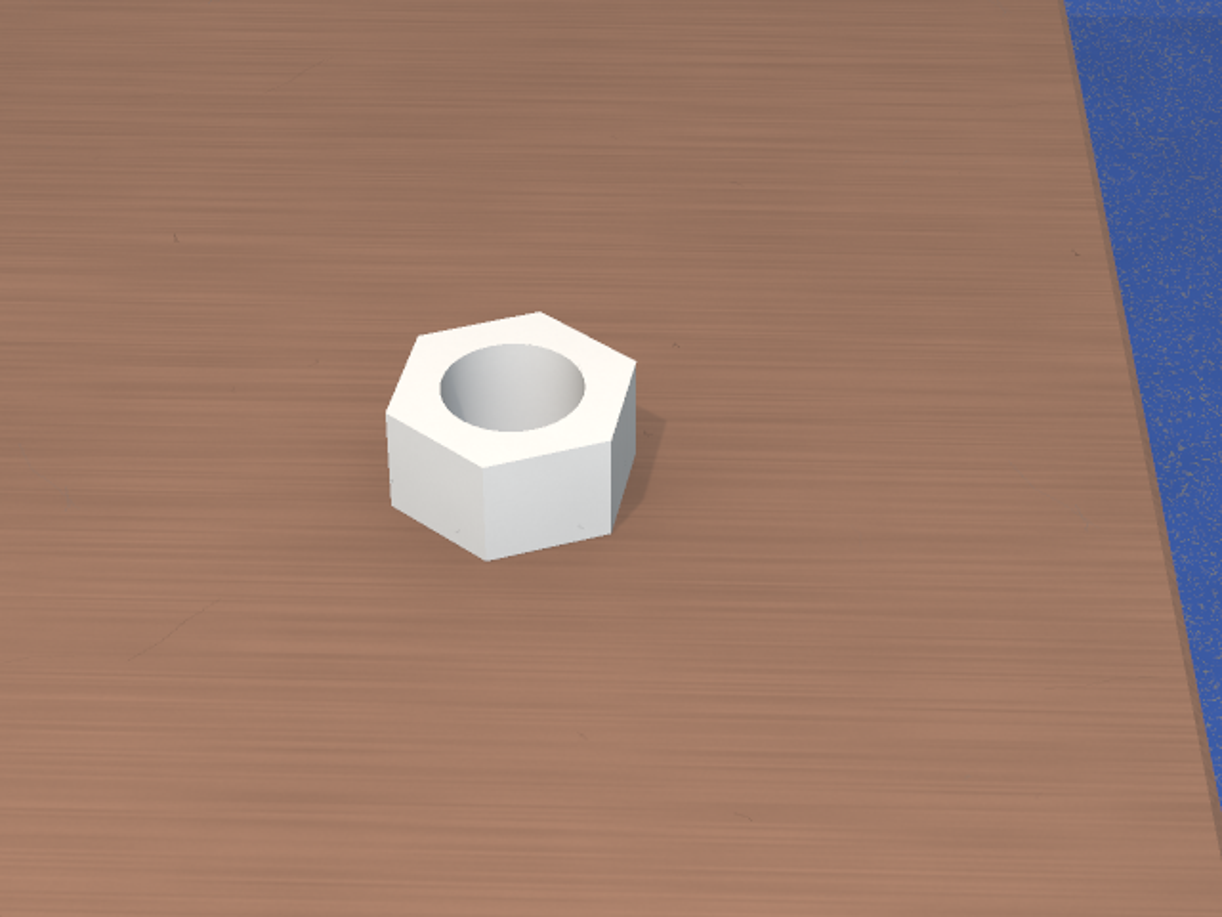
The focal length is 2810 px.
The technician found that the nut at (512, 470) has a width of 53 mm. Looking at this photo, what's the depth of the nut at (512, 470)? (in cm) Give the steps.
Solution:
Physical span = 5.3 cm (from the question)
Endpoints: (388, 436), (634, 436)
Span in pixels = 634 − 388 = 246 px
Distance from the camera = focal length × physical span ÷ span in pixels = 2810 × 5.3 ÷ 246 = 60.5 cm
